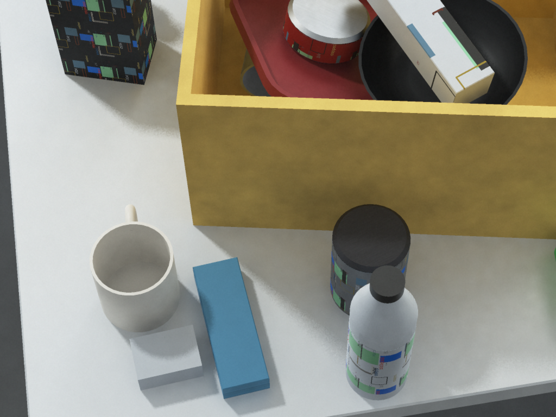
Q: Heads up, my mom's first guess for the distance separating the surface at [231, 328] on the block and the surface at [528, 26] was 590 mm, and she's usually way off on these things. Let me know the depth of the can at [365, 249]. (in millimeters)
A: 1234 mm.
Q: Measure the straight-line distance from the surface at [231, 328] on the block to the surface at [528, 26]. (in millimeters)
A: 508 mm.
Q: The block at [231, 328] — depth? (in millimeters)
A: 1289 mm.
